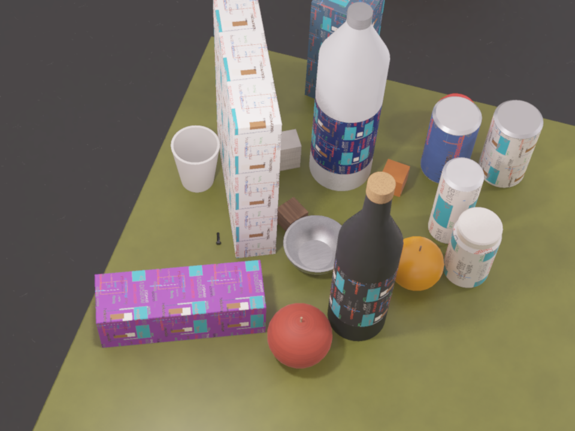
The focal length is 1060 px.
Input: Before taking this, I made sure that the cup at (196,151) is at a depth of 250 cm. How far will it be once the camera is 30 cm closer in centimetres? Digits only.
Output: 220
